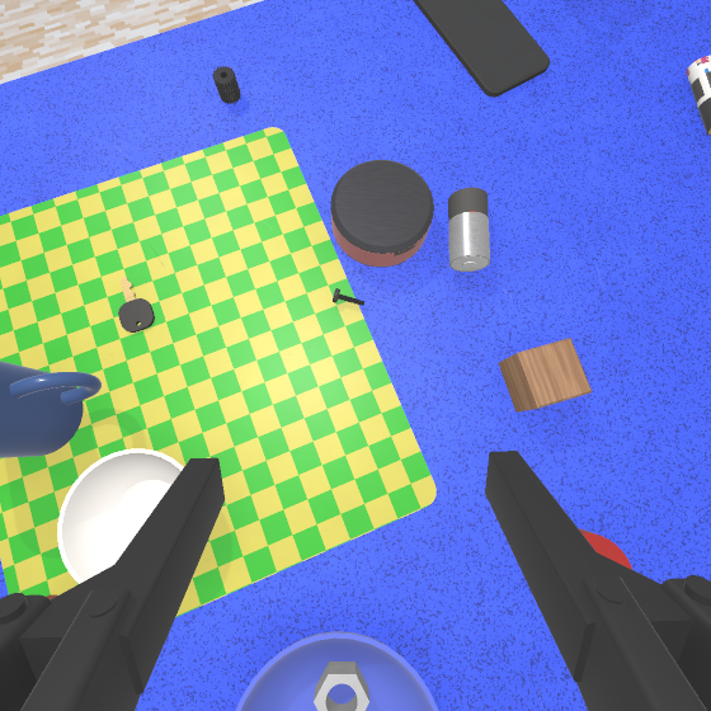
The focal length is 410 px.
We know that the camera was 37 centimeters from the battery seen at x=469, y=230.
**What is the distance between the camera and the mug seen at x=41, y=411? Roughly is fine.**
Roughly 31 centimeters.

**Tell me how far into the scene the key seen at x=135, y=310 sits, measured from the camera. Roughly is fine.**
Roughly 38 centimeters.

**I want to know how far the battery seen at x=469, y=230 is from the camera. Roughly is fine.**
37 centimeters.

